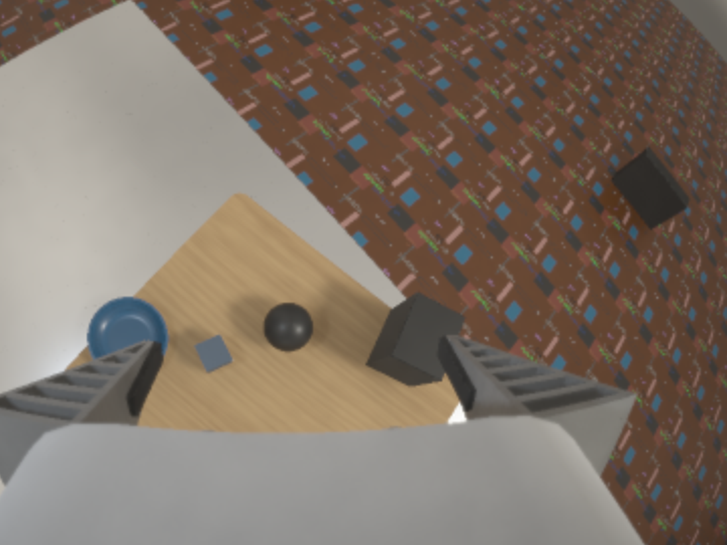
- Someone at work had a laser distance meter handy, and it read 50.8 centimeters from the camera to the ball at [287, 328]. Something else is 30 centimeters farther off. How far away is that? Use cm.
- 80.8 centimeters
